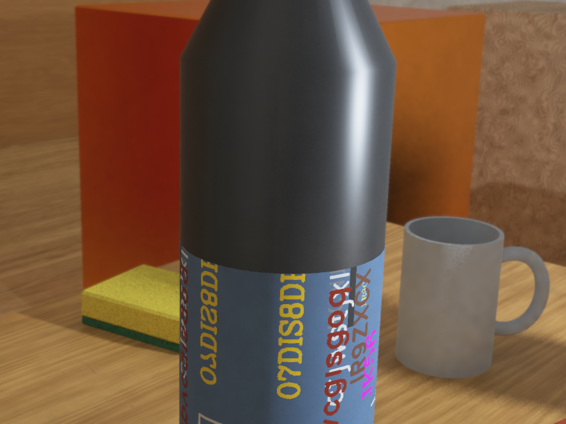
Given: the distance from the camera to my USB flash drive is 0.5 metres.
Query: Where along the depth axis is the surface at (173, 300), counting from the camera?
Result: approx. 0.672 metres
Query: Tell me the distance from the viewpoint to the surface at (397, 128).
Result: approx. 1.779 metres
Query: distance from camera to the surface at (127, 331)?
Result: approx. 0.669 metres
